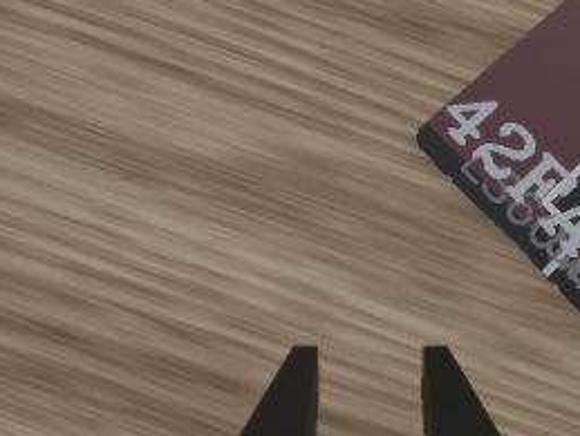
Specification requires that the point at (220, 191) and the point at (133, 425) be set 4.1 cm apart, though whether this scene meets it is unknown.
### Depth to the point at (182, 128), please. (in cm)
about 17.3 cm

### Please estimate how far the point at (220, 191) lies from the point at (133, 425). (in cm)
about 4.6 cm

